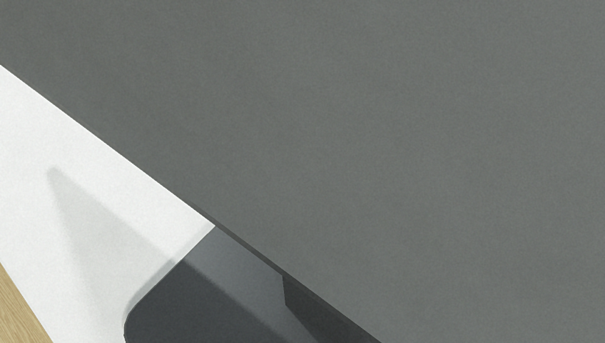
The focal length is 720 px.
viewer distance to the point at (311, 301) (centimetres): 45.6
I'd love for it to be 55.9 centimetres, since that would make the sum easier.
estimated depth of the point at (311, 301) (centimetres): 45.6
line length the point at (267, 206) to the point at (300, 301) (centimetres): 12.4
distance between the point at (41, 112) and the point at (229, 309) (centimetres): 25.3
